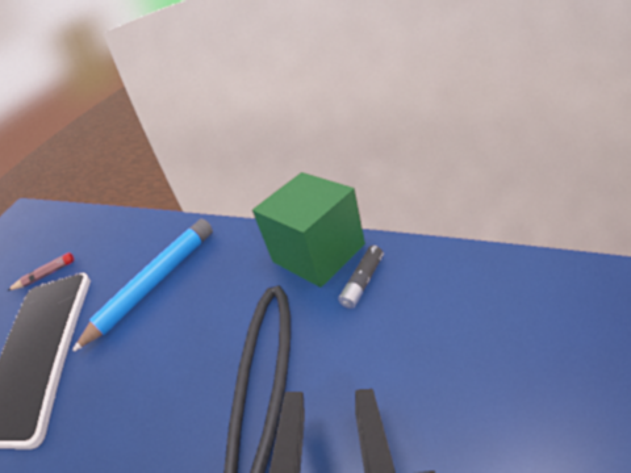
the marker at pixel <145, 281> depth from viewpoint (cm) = 27
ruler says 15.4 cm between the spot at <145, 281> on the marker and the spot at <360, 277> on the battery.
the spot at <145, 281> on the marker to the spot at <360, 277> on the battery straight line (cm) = 15.4
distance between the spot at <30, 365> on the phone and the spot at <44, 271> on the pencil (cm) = 12.3
